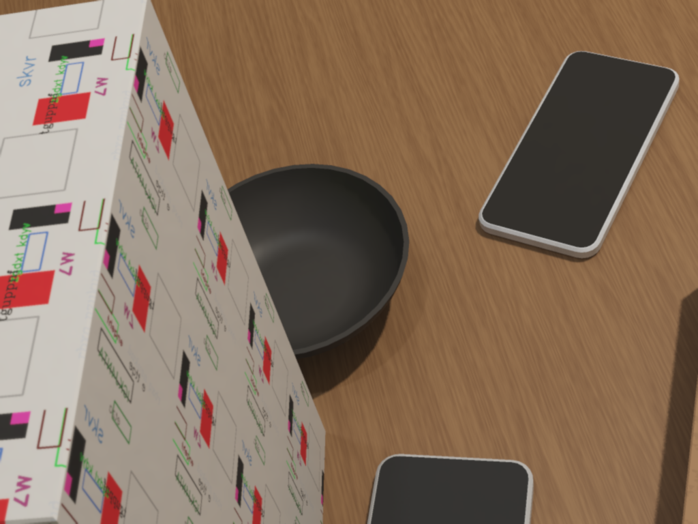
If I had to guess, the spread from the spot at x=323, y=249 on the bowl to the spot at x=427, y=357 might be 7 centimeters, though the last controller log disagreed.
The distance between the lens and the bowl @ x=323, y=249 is 72 centimeters.
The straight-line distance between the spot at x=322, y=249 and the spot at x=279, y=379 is 17 centimeters.
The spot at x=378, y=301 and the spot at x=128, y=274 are 31 centimeters apart.
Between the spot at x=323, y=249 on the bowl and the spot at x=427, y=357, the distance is 10 centimeters.
